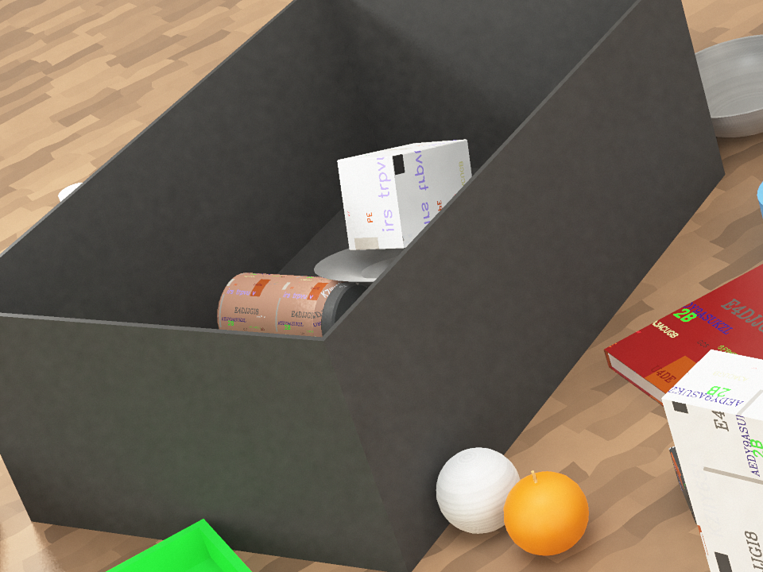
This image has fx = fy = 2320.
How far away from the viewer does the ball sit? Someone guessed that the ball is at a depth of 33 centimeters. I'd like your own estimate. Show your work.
Actual size ≈ 5.5 cm
Edges: (439, 476), (505, 500)
Size in the image = √((505 − 439)² + (500 − 476)²) = 70 px
Distance from the camera = focal length × actual size ÷ size in the image = 2320 × 5.5 ÷ 70 = 182.3 cm
